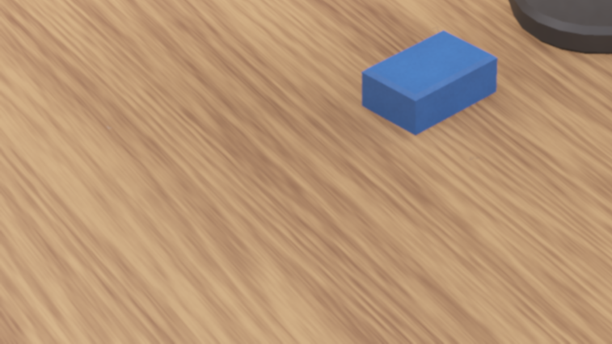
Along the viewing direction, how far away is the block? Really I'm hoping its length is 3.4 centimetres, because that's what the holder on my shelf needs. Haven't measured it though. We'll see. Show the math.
Real size ≈ 3.8 cm
Endpoints: (372, 111), (488, 53)
Size in the image = √((488 - 372)² + (111 - 53)²) = 130 px
Focal length ≈ 1970 px
Depth = focal length × real size / size in the image = 1970 × 3.8 / 130 = 57.6 cm
